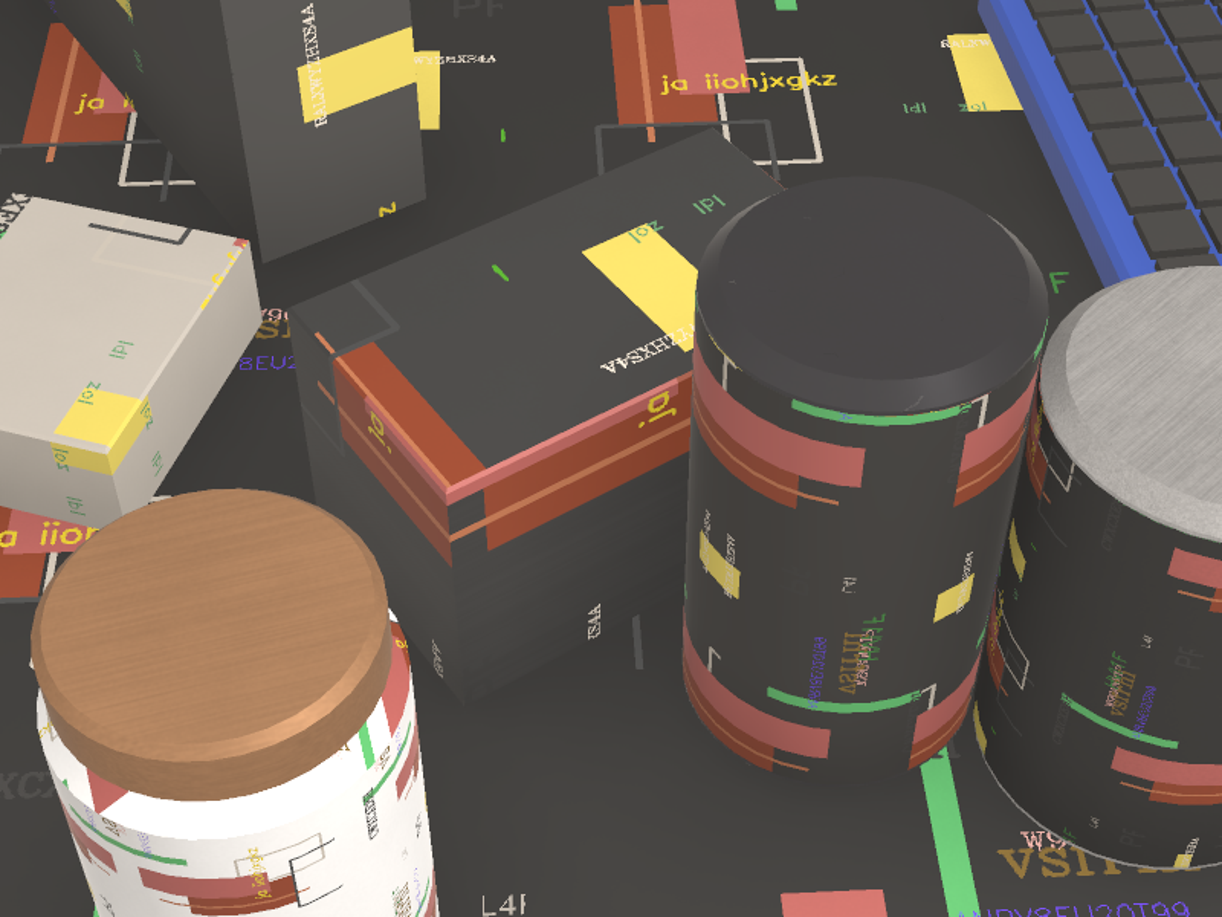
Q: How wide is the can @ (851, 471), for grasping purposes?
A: 6.4 cm
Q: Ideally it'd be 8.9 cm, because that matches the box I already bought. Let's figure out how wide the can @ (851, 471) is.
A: 6.4 cm
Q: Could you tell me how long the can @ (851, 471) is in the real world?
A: 13.2 cm
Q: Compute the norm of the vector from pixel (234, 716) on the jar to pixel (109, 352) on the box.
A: 19.6 cm
